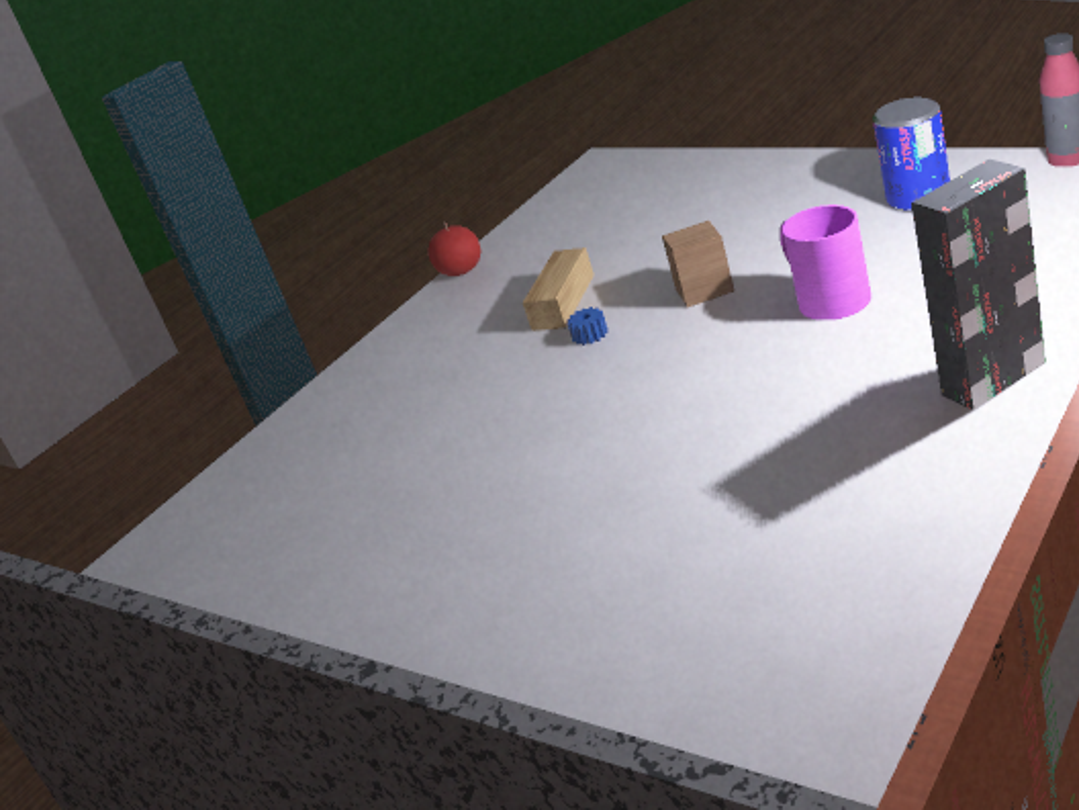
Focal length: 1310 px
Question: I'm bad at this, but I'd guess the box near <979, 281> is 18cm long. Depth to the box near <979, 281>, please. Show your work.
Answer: True size ~ 20.0 cm
Edge pixels: (966, 173), (991, 398)
Size in pixels = sqrt((991 - 966)**2 + (398 - 173)**2) = 226 px
Depth = focal length * true size / size in pixels = 1310 * 20.0 / 226 = 115.9 cm
